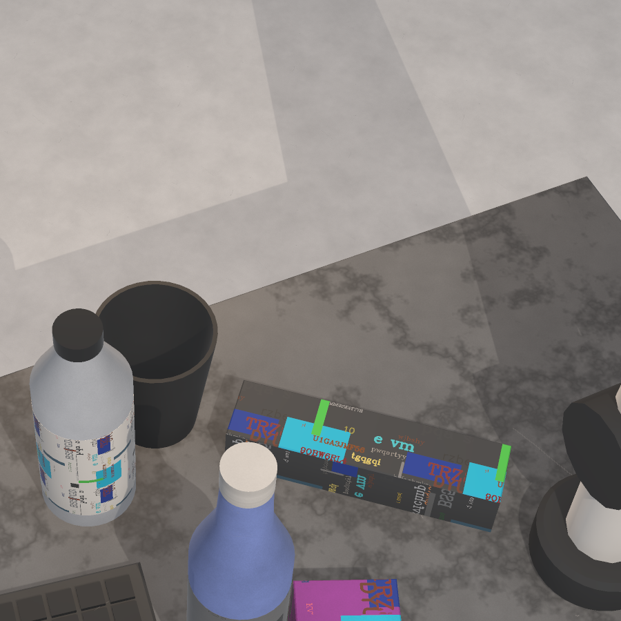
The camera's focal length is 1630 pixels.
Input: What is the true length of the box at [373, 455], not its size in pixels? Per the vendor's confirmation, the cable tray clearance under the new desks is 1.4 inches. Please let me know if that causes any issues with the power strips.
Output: 7.2 inches
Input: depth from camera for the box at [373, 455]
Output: 42.1 inches
